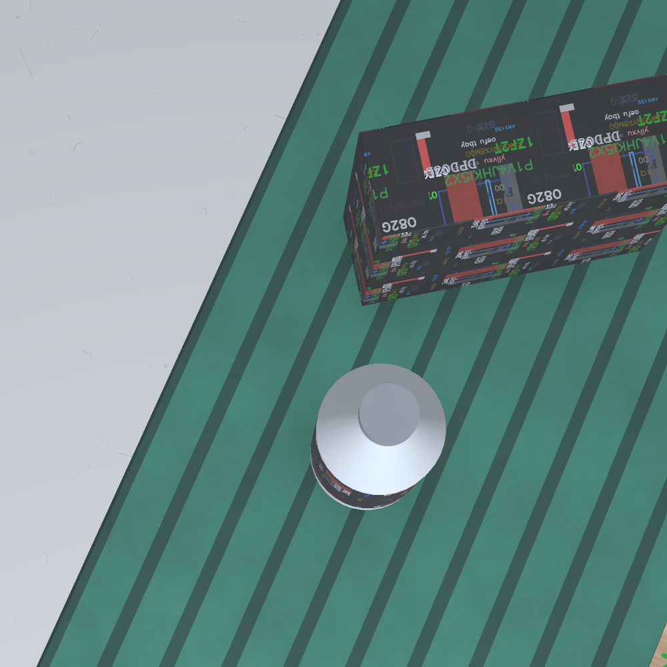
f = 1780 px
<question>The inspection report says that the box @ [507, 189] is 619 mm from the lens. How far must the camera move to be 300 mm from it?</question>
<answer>319 mm</answer>
